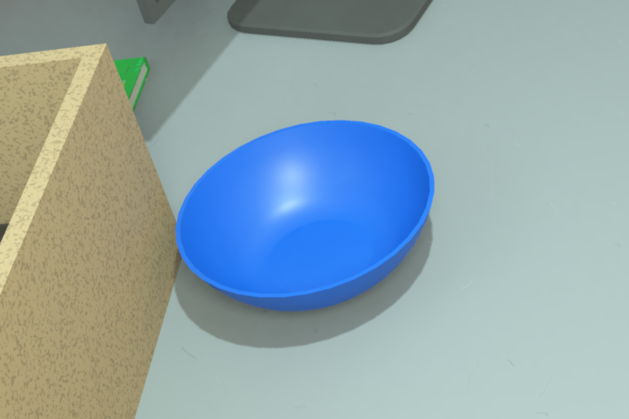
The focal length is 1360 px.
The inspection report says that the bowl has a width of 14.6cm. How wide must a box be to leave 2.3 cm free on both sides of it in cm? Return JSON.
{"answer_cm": 19.2}
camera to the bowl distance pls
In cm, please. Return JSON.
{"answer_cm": 82}
